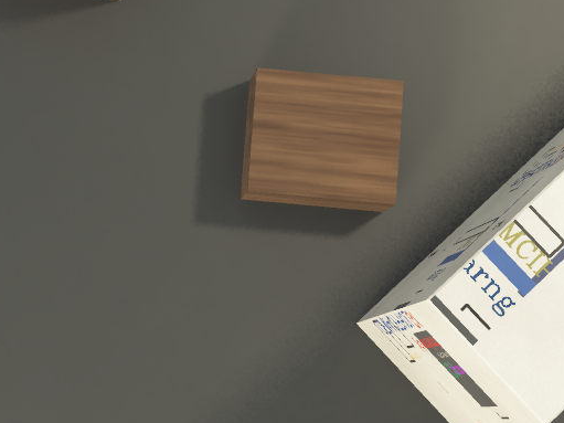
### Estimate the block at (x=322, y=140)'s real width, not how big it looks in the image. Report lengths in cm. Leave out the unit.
6.5

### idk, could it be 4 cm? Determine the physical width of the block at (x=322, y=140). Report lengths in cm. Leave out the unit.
6.5

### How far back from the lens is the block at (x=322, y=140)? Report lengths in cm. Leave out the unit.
86.4

